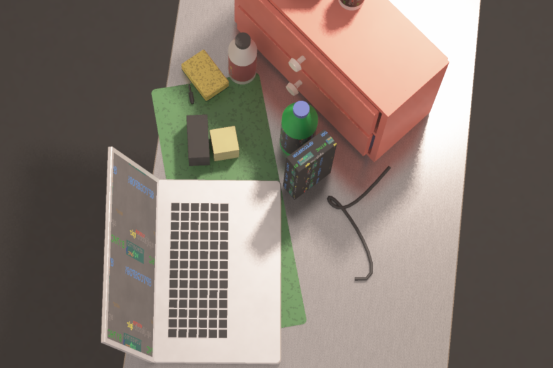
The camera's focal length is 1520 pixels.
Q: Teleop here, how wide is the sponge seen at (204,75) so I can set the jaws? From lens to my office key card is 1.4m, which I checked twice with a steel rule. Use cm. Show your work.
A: Distance ≈ 300.8 cm
Endpoints: (192, 84), (217, 66)
Apparent span = √((217 − 192)² + (84 − 66)²) = 31 px
Real span = distance × apparent span / focal length = 300.8 × 31 / 1520 = 6.1 cm
